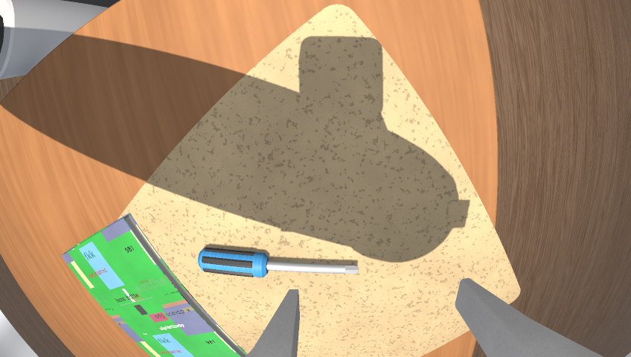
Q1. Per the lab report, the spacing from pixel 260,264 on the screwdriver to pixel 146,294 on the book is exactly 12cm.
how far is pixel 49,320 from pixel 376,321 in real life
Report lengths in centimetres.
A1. 47.9

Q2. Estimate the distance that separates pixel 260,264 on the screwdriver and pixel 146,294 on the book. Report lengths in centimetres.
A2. 12

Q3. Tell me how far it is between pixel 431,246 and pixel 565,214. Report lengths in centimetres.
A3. 117.5

